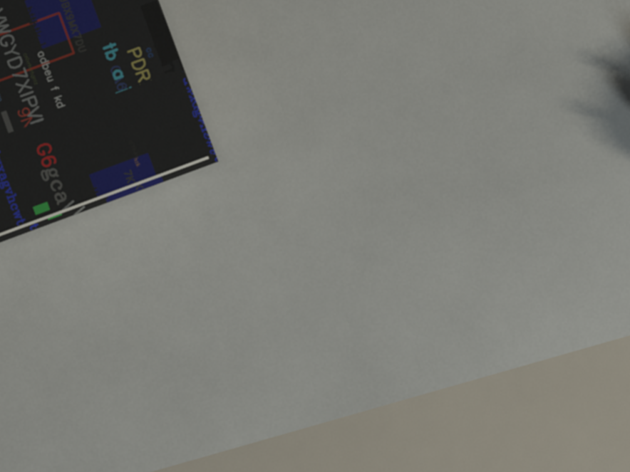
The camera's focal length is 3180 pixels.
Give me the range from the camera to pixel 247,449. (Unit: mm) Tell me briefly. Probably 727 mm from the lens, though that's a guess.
The camera depth at pixel 247,449 is 1363 mm.
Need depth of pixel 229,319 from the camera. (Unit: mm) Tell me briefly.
The camera depth at pixel 229,319 is 810 mm.
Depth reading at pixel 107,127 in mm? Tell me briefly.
The camera depth at pixel 107,127 is 776 mm.
